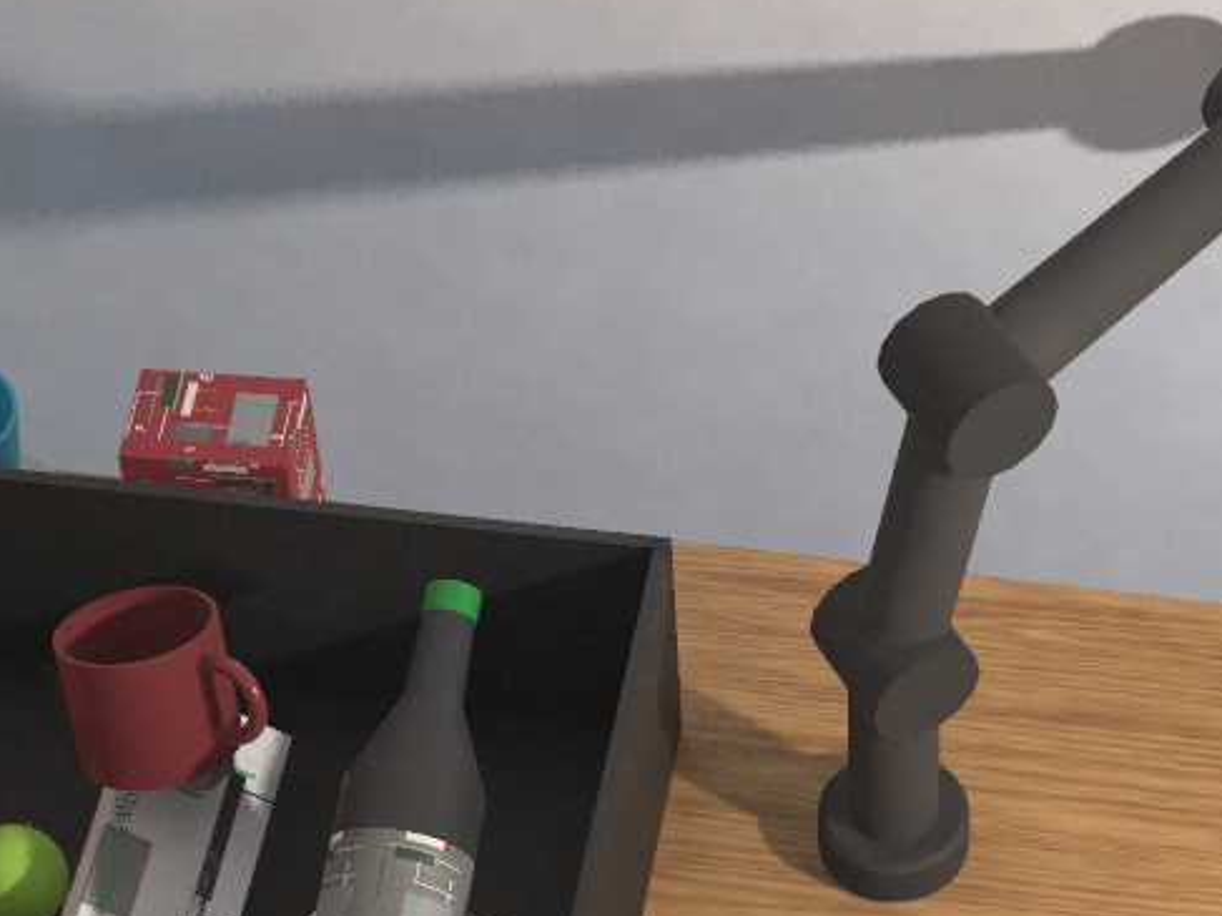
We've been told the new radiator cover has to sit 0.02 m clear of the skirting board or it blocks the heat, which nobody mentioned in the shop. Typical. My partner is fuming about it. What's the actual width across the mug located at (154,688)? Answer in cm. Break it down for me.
Depth ≈ 225.2 cm
Opposite edges: (70, 707), (240, 665)
Apparent size = √((240 − 70)² + (707 − 665)²) = 175 px
Focal length ≈ 4240 px
Physical size = depth × apparent size ÷ focal length = 225.2 × 175 ÷ 4240 = 9.3 cm
